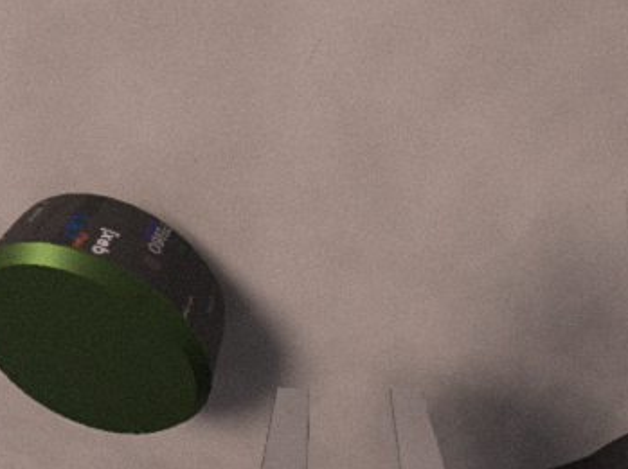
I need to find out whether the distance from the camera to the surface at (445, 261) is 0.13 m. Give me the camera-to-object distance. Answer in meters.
approx. 0.145 m
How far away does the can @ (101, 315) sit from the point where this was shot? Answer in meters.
approx. 0.113 m
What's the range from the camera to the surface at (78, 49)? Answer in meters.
approx. 0.108 m
